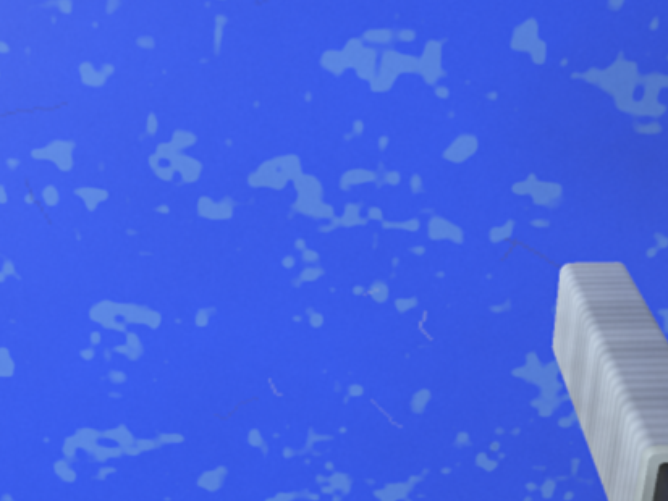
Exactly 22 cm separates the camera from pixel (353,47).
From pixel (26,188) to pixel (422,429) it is 13.2 cm.
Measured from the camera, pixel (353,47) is 22 cm away.
